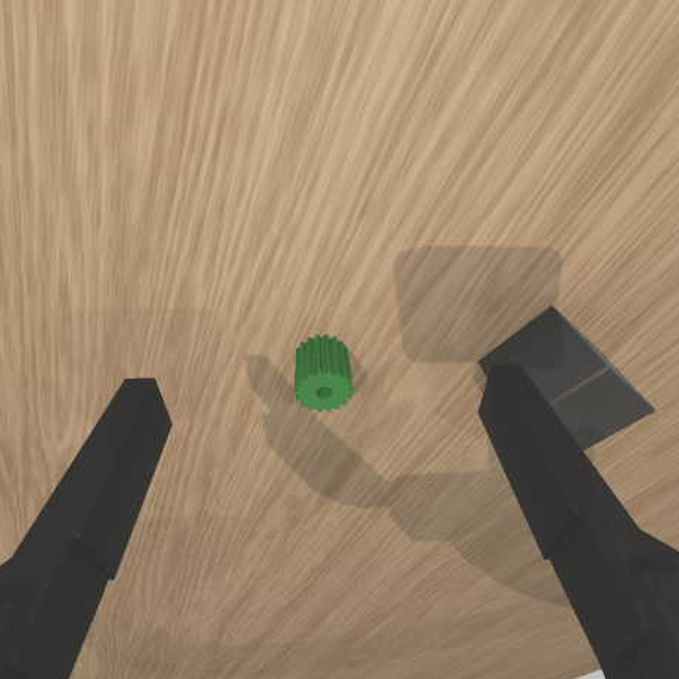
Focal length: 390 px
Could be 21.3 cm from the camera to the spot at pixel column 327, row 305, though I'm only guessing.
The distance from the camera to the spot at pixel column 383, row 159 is 12 cm.
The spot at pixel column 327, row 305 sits 15.3 cm from the camera.
